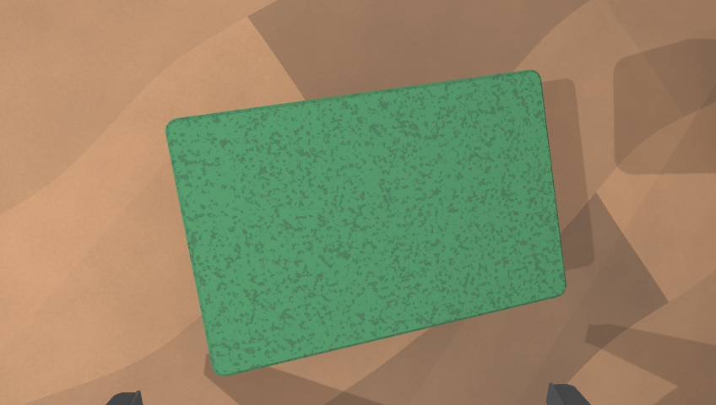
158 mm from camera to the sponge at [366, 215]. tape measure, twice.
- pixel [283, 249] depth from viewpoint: 153 mm
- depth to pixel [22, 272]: 182 mm
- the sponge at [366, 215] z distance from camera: 158 mm
